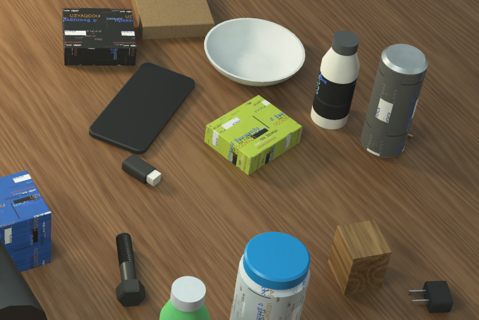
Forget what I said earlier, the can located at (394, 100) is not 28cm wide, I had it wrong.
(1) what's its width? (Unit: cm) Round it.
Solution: 5cm
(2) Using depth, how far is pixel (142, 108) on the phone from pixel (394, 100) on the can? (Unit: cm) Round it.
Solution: 29cm
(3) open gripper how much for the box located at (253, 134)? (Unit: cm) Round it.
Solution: 9cm
